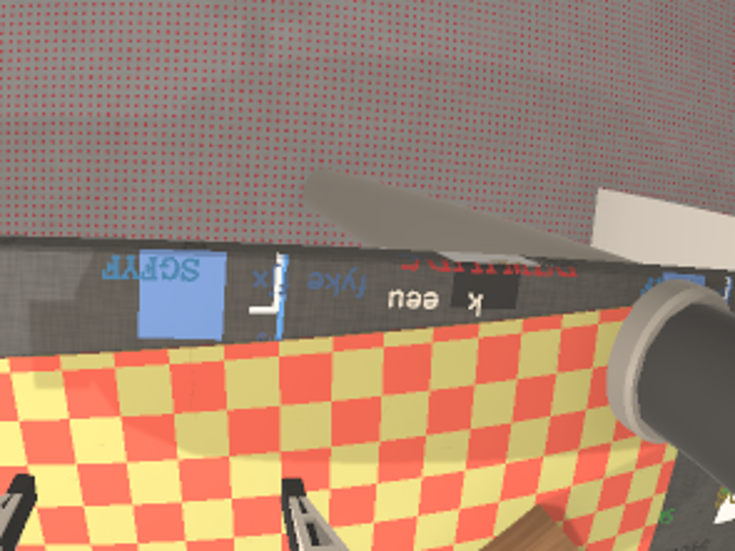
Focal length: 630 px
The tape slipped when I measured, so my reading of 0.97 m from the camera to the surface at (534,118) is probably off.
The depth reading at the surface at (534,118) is 1.272 m.
